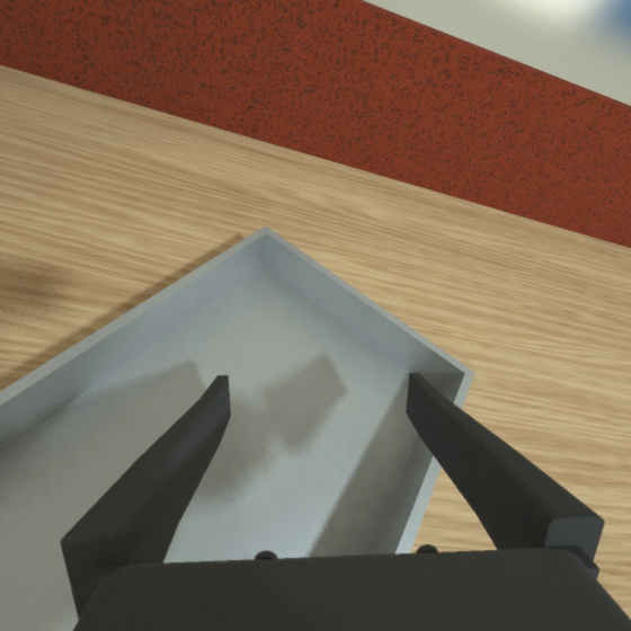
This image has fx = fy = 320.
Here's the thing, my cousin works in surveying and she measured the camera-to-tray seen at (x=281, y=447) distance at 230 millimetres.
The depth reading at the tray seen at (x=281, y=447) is 230 millimetres.
